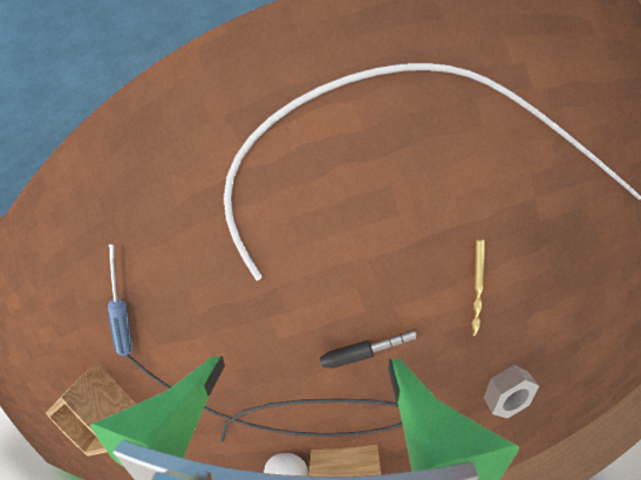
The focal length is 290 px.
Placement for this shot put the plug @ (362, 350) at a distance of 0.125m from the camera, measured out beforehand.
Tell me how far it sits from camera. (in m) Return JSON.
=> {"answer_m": 0.125}
